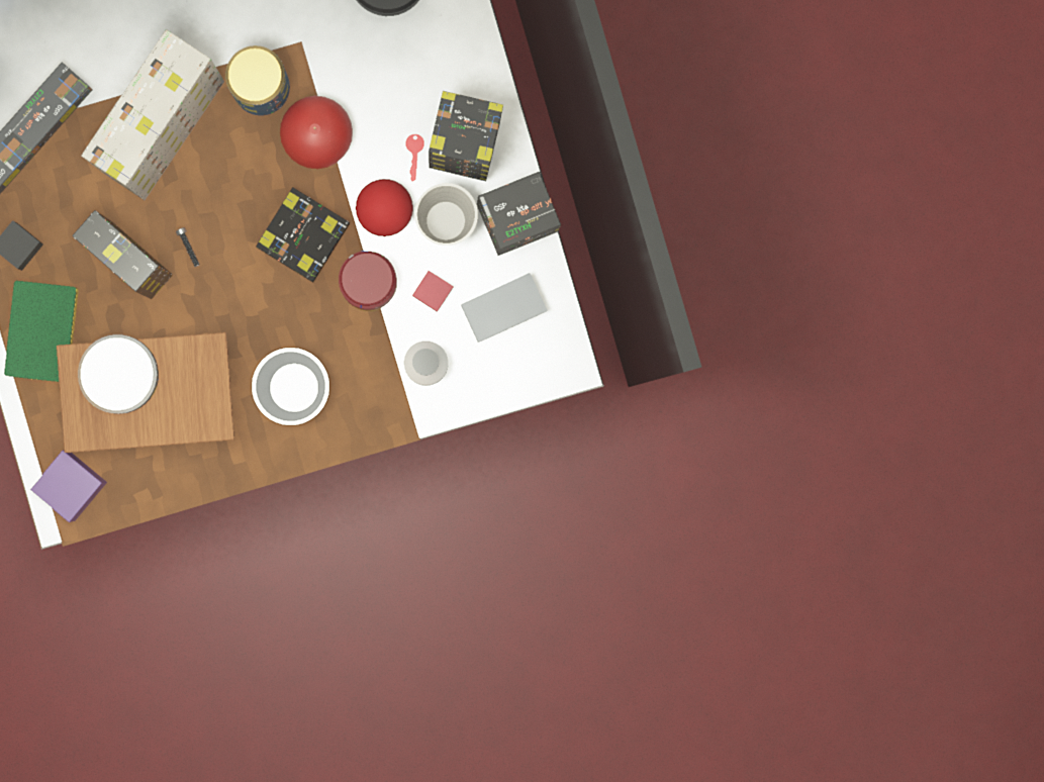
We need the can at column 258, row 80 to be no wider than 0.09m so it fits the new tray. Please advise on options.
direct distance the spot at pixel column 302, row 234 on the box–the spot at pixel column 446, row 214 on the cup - 0.17m
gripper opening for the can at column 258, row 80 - 0.06m
